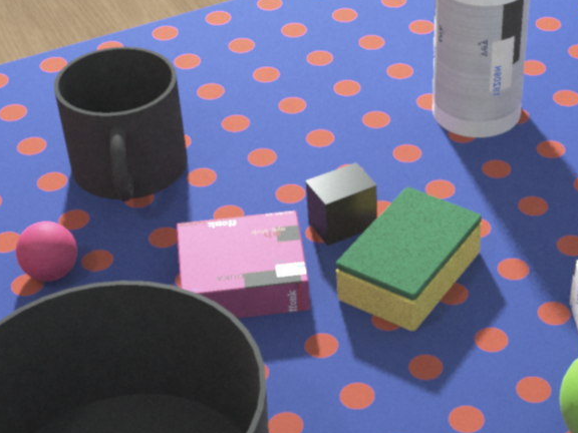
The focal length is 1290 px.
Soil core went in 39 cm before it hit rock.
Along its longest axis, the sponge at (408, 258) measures 9.8 cm.
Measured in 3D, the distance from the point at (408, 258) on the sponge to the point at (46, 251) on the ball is 23.8 cm.
